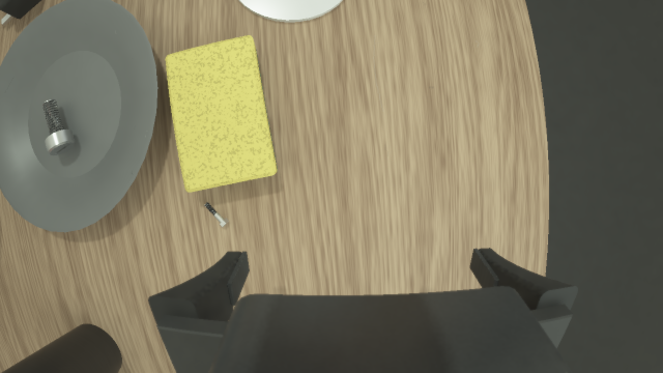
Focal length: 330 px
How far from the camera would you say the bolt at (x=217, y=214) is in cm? 20.8 centimetres.
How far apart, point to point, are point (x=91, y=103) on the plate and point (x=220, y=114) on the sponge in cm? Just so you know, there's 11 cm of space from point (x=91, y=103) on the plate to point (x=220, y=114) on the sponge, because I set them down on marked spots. 11 centimetres.
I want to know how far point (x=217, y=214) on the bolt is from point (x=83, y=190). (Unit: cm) 10.4 centimetres.
